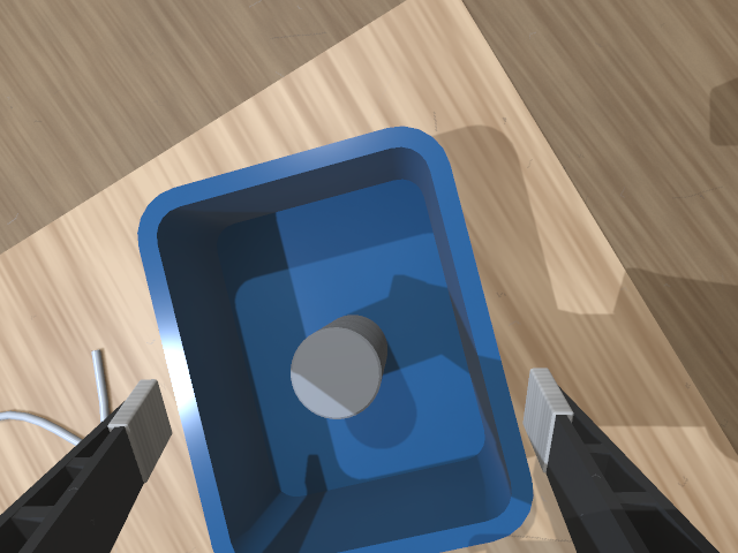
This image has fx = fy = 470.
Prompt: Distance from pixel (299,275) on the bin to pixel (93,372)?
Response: Going straight from pixel (299,275) on the bin to pixel (93,372) covers 12 centimetres.

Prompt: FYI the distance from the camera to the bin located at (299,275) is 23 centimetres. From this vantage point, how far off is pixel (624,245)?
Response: The z-distance from the camera to pixel (624,245) is 22.3 centimetres.

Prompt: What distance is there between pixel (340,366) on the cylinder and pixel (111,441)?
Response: Going straight from pixel (340,366) on the cylinder to pixel (111,441) covers 8.2 centimetres.

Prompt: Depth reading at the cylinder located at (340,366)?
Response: The depth of the cylinder located at (340,366) is 17 centimetres.

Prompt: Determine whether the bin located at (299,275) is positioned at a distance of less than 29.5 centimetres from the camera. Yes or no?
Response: yes

